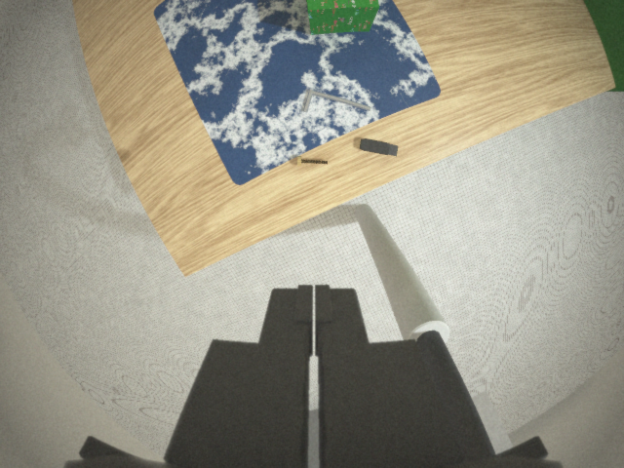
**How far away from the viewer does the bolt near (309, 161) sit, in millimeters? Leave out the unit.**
344

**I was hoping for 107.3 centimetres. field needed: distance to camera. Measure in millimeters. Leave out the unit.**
344

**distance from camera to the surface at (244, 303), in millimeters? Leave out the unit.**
1502

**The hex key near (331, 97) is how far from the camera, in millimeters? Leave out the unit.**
317

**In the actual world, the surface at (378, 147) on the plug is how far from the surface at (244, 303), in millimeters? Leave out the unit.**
1378

